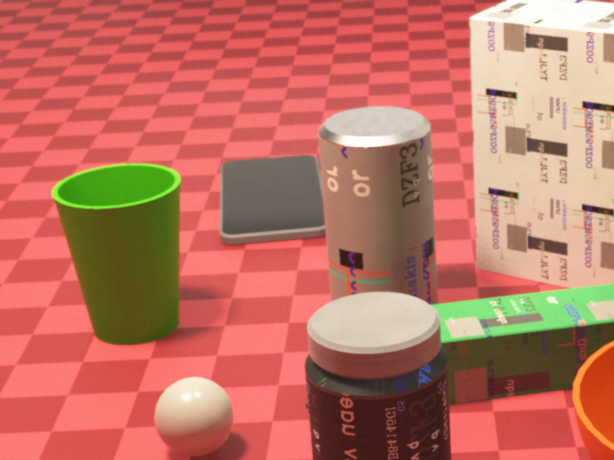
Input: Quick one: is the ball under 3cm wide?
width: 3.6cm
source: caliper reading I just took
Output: No
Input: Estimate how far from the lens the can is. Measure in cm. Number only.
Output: 71.2
